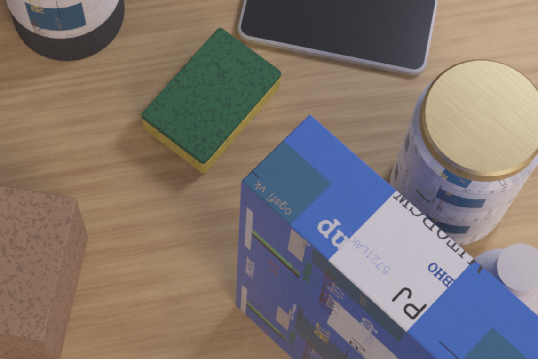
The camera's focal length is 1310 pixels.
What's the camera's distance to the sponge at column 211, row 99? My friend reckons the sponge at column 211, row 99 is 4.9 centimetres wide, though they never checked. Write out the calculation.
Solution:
Actual size ~ 6.5 cm
Opposite edges: (179, 71), (244, 127)
Size in the image = sqrt((244 - 179)**2 + (127 - 71)**2) = 86 px
Distance from the camera = focal length * actual size / size in the image = 1310 * 6.5 / 86 = 99.0 cm
